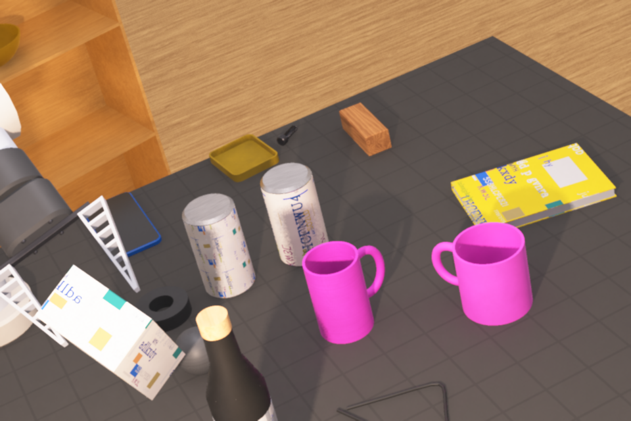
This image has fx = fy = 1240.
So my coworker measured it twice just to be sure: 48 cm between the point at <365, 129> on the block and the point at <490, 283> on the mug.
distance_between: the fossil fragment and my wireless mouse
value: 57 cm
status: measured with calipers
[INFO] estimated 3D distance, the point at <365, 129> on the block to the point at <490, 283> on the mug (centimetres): 48
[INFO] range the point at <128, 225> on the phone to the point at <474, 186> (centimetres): 52
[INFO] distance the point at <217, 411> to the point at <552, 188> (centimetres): 64
